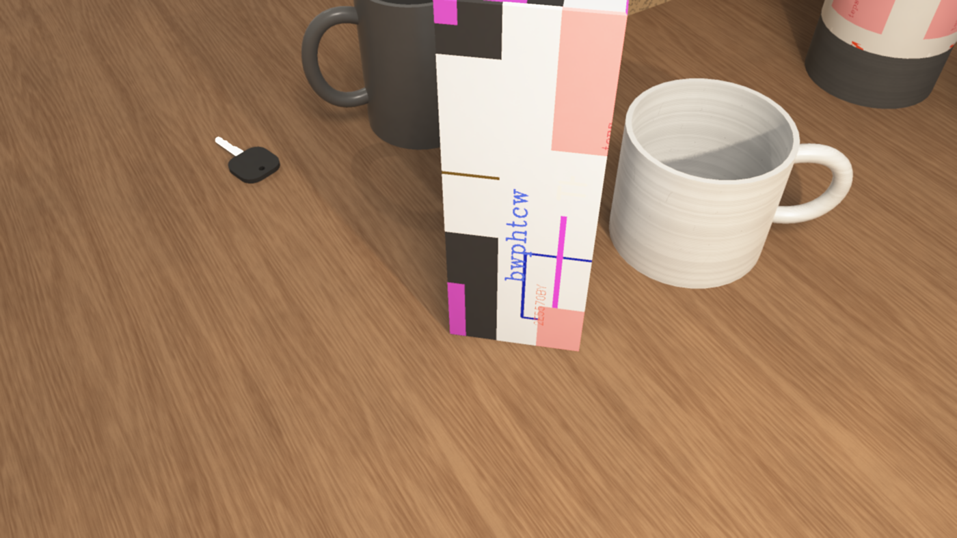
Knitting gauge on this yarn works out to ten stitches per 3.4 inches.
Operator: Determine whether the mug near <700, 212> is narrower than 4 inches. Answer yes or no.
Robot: No.
